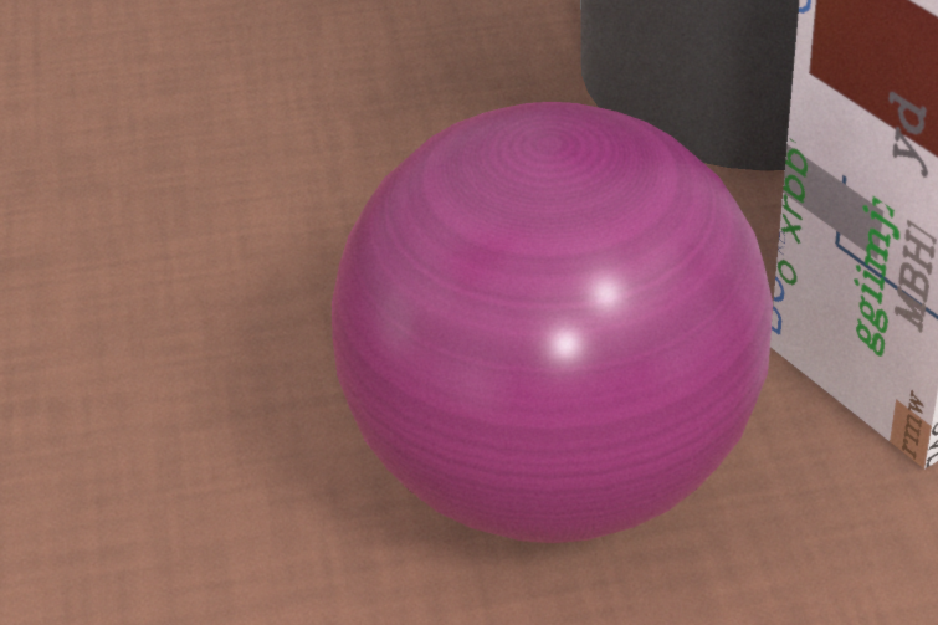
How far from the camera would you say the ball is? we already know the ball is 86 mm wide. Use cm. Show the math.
Actual size ≈ 8.6 cm (from the question)
Opposite edges: (332, 322), (770, 322)
Size in pixels = 770 − 332 = 438 px
Focal length ≈ 1900 px
Depth = focal length × actual size ÷ size in pixels = 1900 × 8.6 ÷ 438 = 37.3 cm
